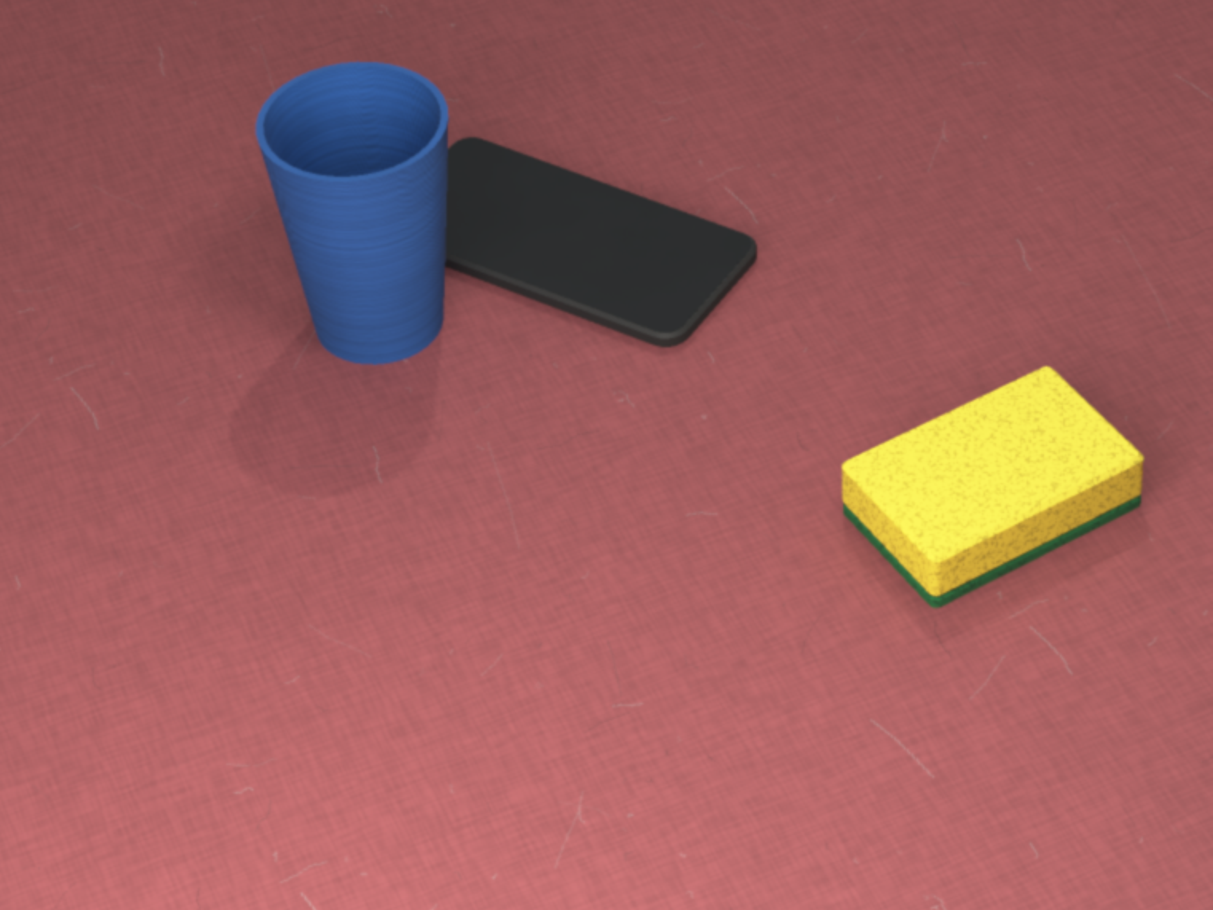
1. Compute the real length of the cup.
0.4 feet
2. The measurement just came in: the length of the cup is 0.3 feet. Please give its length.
0.3 feet
